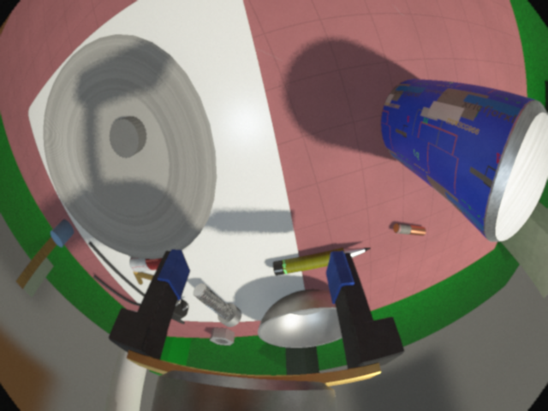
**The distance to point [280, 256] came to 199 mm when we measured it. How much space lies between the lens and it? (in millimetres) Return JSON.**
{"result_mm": 199}

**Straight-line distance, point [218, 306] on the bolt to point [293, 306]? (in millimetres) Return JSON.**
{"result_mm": 95}

